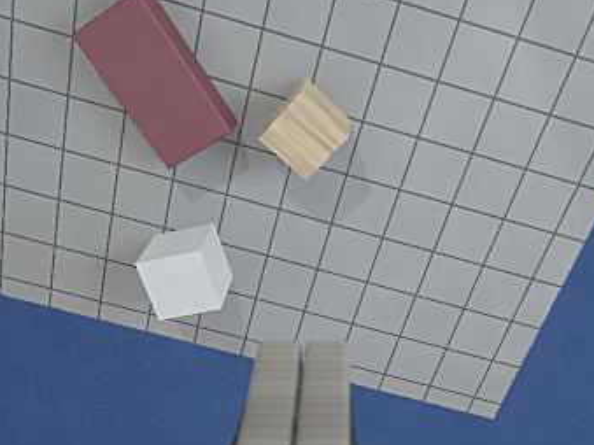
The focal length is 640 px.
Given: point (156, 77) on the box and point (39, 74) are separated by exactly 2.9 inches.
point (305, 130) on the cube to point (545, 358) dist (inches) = 53.7
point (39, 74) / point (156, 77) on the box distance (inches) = 2.9
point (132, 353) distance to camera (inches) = 62.7
